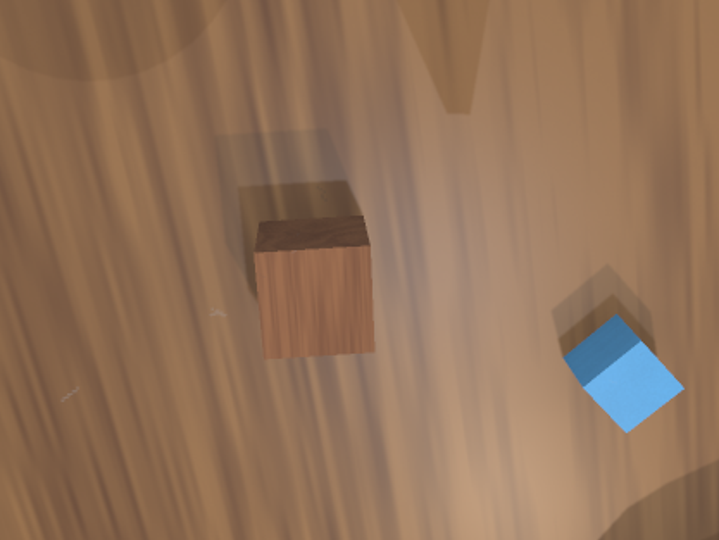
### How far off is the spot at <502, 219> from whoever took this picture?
I'd say 0.236m.

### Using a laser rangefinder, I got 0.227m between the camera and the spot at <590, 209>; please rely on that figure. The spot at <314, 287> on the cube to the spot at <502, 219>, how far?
Straight line: 0.056m.

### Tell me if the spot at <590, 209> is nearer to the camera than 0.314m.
Yes.

